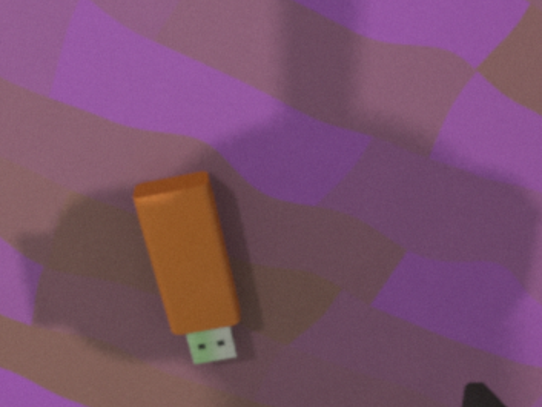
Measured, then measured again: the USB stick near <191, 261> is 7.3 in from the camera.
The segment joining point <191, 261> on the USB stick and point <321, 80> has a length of 2.2 in.
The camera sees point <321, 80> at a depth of 6.9 in.
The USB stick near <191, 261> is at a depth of 7.3 in.
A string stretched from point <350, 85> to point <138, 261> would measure 2.8 in.
